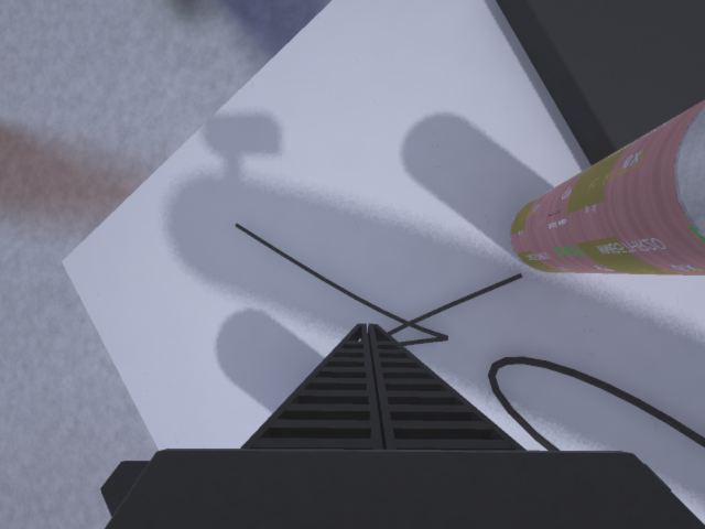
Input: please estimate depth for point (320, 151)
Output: 23 centimeters
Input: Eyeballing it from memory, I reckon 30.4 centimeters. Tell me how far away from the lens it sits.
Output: 23 centimeters
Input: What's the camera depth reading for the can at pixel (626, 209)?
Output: 8.8 centimeters
